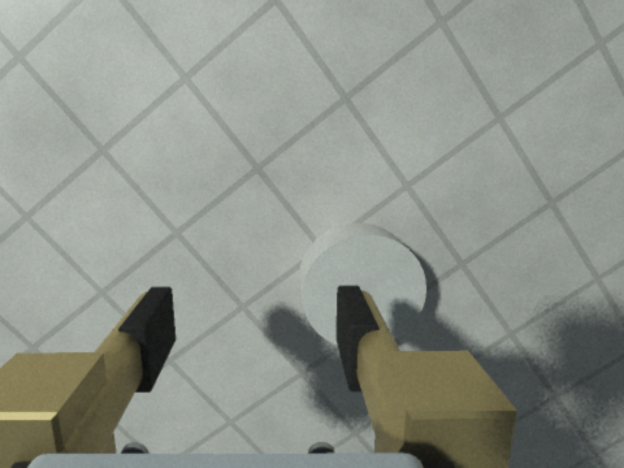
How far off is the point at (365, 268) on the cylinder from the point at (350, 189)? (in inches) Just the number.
1.6

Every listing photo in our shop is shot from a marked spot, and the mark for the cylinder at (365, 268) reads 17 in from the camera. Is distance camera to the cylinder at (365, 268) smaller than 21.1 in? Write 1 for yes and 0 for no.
1

